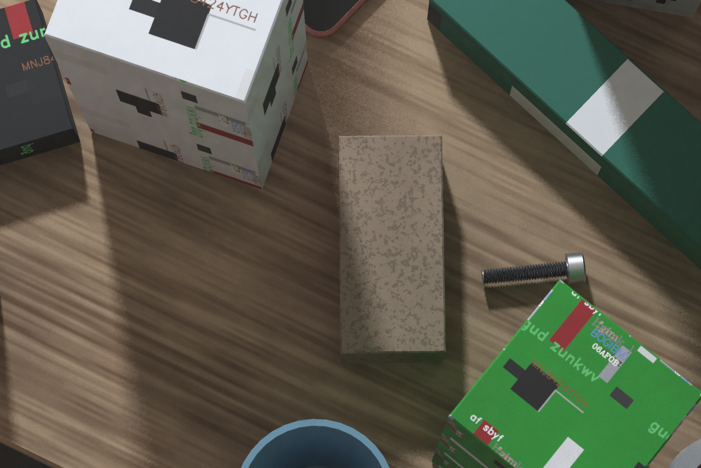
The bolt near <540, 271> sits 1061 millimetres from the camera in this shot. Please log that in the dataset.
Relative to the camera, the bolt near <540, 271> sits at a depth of 1061 millimetres.
